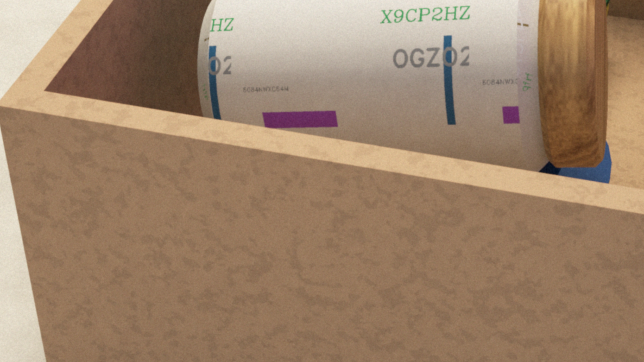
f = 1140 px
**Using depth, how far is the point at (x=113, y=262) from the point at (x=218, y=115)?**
5.6 cm

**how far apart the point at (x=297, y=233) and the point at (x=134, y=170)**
4.4 cm

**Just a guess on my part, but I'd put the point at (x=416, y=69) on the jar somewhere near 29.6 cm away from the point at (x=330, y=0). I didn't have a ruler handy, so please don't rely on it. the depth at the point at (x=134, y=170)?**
28.8 cm

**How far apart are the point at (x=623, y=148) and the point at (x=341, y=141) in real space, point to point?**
22.7 cm

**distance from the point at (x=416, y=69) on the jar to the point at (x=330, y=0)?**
3.4 cm

